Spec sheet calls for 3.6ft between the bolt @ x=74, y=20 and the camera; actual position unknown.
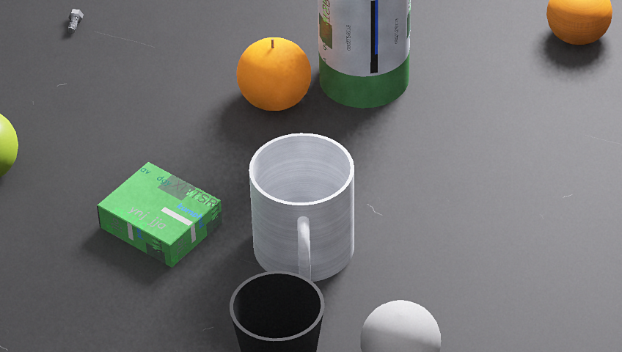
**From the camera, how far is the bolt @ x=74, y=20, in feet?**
about 6.3ft

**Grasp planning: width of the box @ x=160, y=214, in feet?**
about 0.3ft

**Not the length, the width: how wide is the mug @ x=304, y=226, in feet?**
about 0.3ft

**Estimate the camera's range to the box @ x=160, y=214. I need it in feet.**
about 5.5ft

